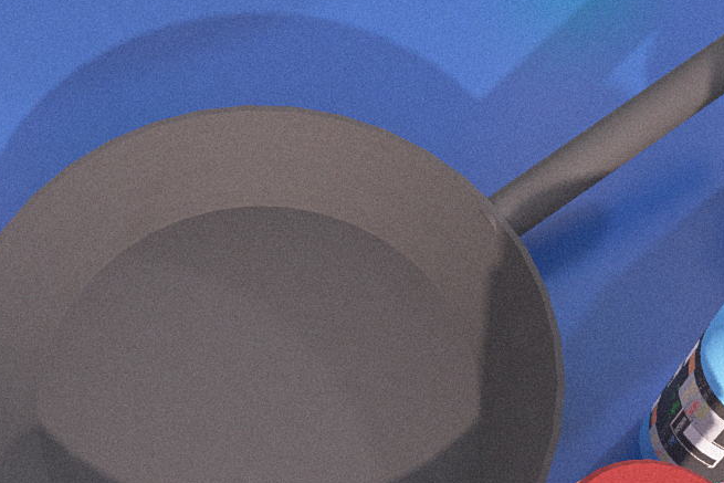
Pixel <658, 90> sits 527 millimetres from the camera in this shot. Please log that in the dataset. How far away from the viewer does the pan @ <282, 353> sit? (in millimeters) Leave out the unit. 514
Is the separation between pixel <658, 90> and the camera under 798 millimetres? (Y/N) Y
